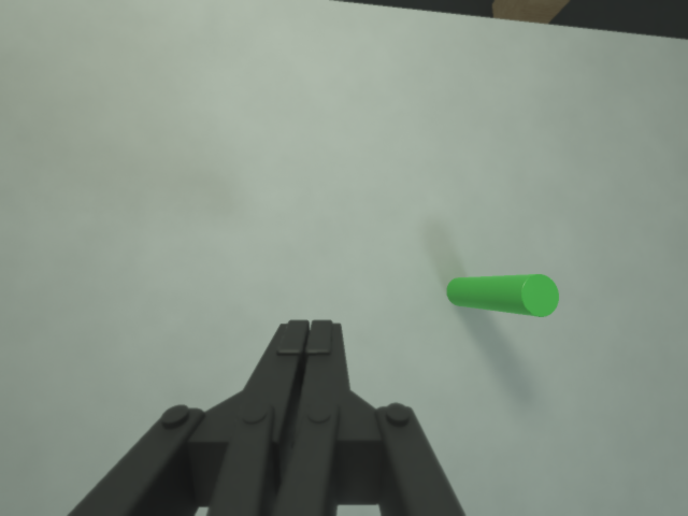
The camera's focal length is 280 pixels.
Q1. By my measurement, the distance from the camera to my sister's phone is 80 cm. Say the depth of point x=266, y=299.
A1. 23 cm

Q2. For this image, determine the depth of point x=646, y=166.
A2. 30.4 cm

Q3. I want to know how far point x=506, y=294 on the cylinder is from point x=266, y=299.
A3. 17.5 cm

